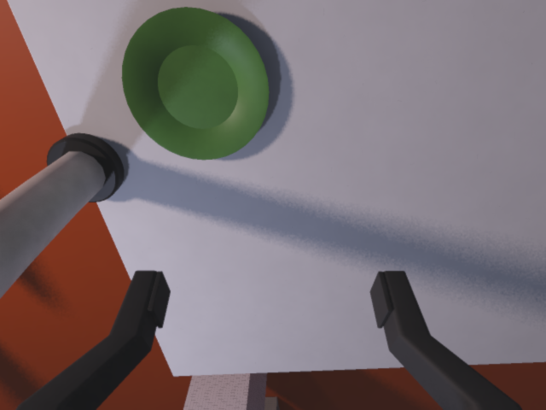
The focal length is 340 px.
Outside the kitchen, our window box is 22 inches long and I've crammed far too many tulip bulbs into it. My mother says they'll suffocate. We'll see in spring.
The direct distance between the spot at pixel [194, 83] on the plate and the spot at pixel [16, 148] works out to 47 inches.
